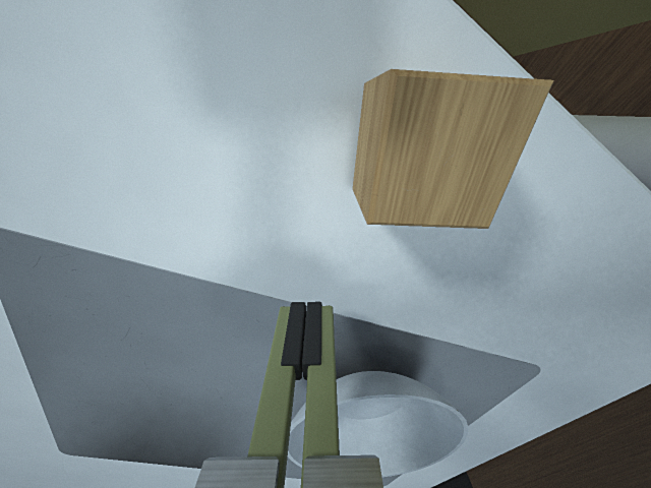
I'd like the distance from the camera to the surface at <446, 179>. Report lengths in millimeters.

71 mm from the camera.

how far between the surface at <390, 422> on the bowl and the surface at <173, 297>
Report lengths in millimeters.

Estimated: 211 mm.

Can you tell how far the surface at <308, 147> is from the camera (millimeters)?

105 mm or so.

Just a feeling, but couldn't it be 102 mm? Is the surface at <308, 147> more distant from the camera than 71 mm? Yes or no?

Yes.

